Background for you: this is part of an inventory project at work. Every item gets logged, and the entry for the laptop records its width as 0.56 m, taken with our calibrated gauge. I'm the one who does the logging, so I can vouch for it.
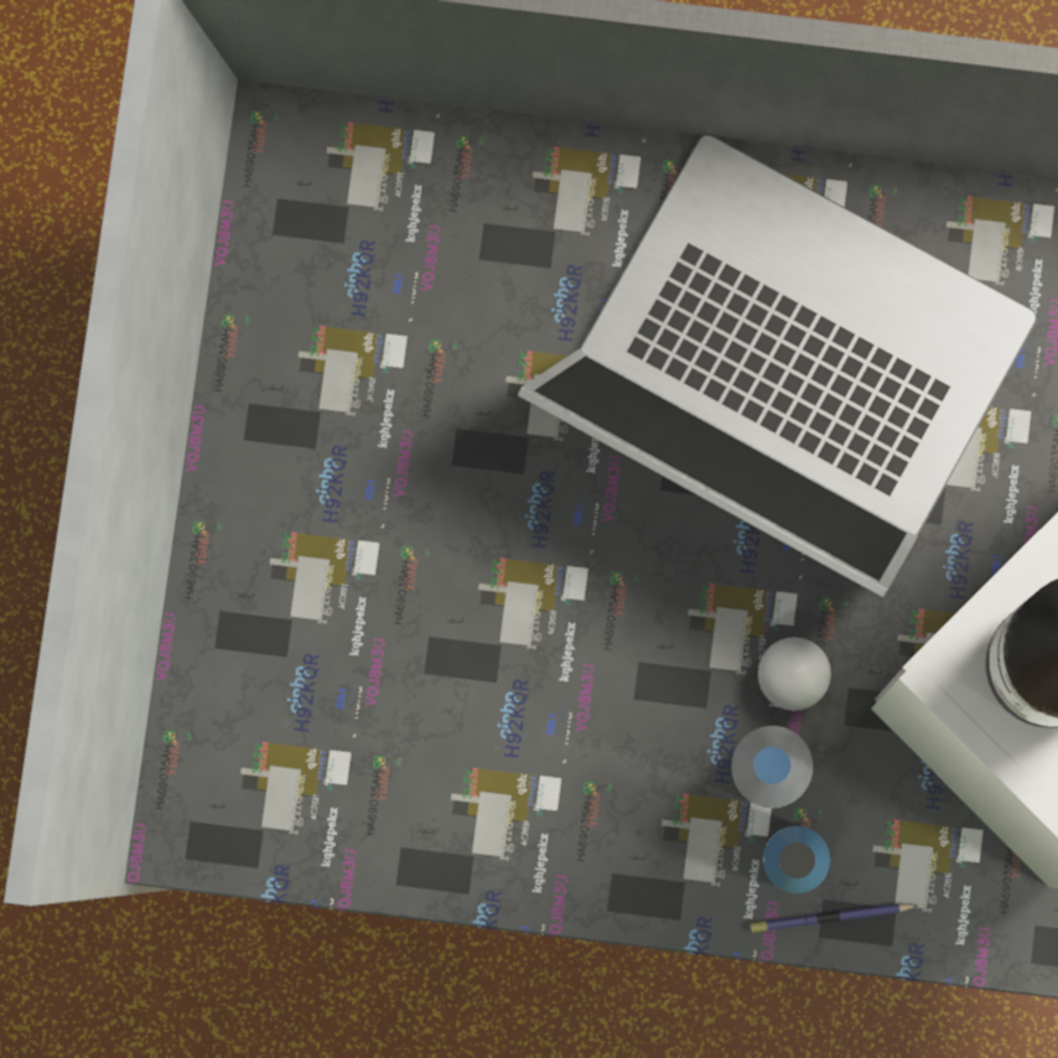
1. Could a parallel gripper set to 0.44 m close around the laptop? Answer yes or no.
no
